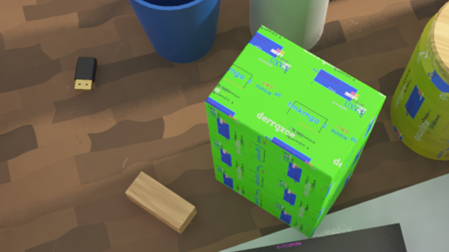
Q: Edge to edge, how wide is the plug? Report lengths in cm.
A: 1.8 cm
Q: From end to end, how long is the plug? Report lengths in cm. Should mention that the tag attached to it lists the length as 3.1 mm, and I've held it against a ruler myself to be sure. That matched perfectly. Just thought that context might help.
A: It looks closer to 3.1 cm, so I'd double-check that 3.1 mm.
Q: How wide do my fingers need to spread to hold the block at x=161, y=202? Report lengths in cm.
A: 2.4 cm
